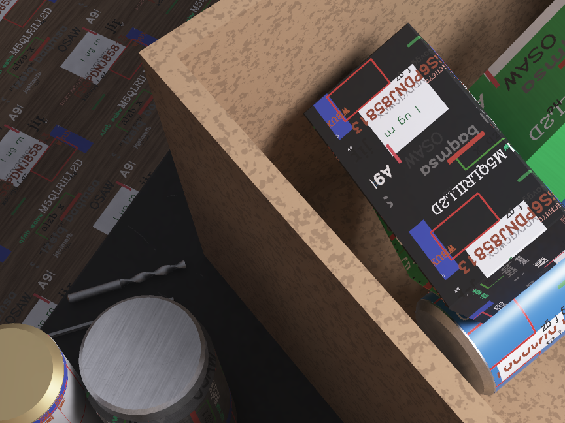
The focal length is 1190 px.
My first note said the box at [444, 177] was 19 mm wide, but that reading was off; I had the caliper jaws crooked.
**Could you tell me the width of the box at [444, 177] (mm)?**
about 73 mm

